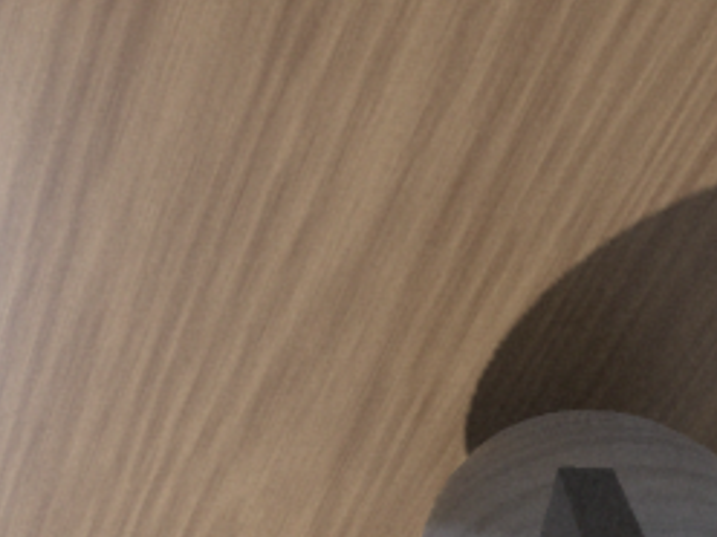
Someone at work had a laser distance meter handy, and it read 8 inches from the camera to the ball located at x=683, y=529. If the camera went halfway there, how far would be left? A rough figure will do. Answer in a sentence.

That would be 4 inches.

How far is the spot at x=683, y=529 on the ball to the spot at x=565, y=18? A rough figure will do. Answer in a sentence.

The direct distance between the spot at x=683, y=529 on the ball and the spot at x=565, y=18 works out to 3 inches.

